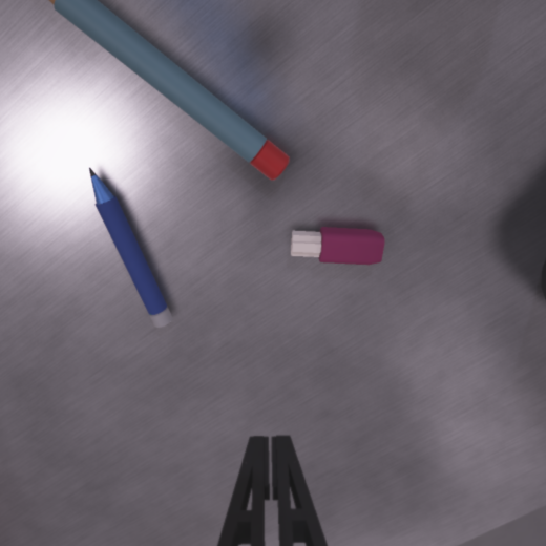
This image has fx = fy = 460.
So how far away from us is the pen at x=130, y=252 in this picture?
23.9 centimetres.
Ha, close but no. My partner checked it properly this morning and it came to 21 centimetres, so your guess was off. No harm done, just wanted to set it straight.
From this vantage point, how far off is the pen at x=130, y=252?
21 centimetres.
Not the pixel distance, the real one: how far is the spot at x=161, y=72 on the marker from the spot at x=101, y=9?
2.9 centimetres.
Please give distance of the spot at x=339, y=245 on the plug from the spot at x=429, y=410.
12.4 centimetres.
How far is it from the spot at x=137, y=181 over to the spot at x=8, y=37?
7.1 centimetres.
